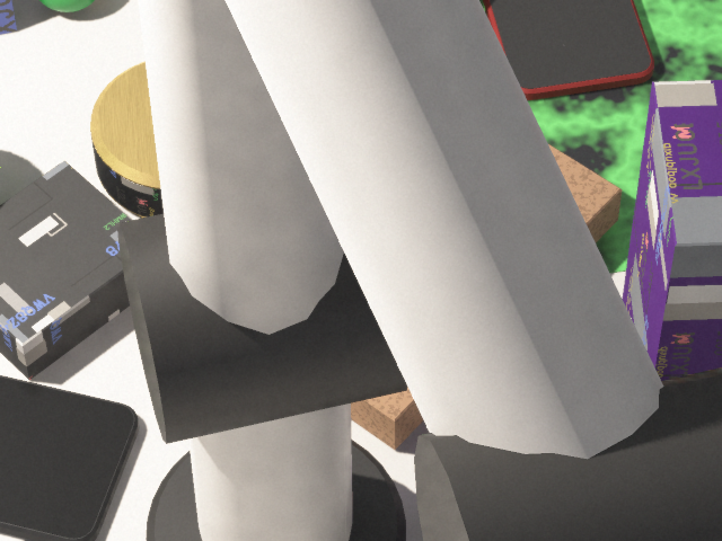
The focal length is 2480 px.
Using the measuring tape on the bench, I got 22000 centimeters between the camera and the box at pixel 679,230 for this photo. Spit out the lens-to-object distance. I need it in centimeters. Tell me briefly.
About 97.7 centimeters, going by the photo. Is 22000 centimeters a typo?
